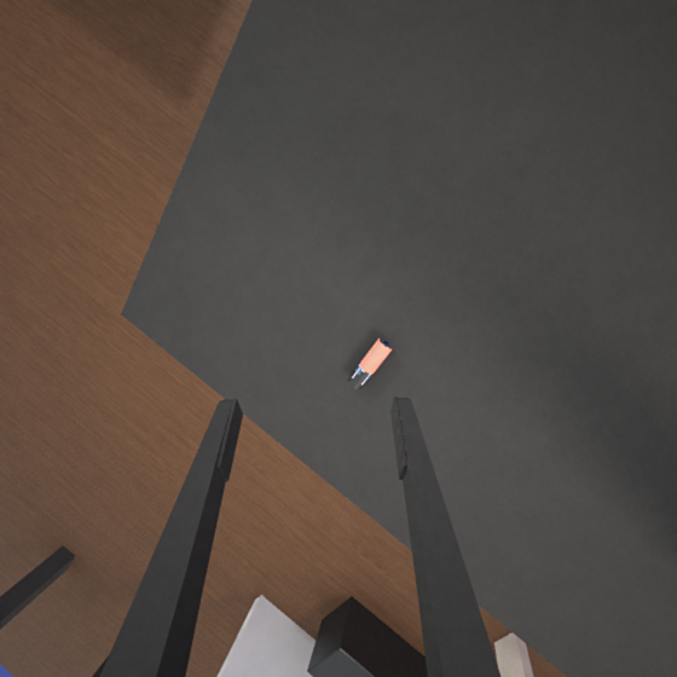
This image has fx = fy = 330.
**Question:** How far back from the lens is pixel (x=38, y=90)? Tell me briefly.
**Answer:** About 126.2 cm.

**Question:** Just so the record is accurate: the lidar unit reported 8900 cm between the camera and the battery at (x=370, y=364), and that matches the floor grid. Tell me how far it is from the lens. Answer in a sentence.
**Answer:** 8900 cm can't be right. It looks like about 40.5 cm.

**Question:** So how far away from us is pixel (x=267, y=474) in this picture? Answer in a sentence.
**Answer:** It's about 146.9 cm away.

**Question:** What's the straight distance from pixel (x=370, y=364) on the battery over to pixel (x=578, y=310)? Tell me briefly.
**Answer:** Estimated: 23.1 cm.

